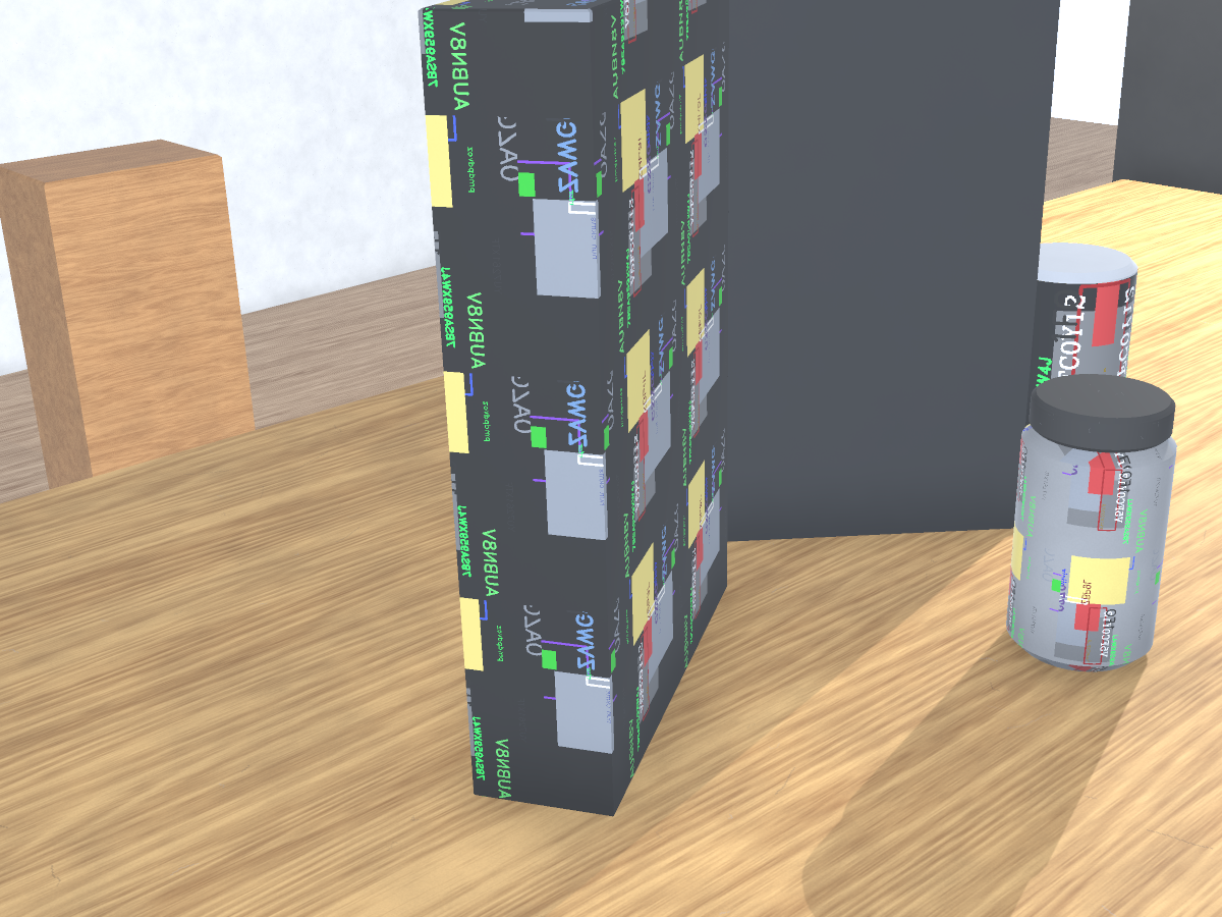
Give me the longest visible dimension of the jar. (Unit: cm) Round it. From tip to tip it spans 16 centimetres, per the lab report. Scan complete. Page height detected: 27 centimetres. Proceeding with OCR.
16 centimetres.

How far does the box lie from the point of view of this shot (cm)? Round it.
64 centimetres.

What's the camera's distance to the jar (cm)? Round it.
79 centimetres.

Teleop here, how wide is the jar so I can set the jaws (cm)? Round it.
8 centimetres.

